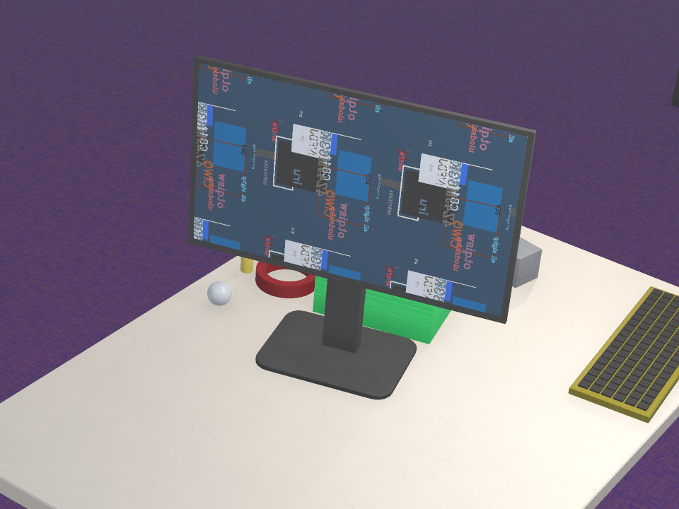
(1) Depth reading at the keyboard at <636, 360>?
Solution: 8.2ft
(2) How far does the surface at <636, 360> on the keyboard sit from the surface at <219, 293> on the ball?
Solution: 2.2ft
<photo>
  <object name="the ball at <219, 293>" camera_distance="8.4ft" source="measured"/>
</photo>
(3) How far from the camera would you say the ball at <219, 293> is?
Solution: 8.4ft
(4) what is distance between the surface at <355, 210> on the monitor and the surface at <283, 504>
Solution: 1.5ft
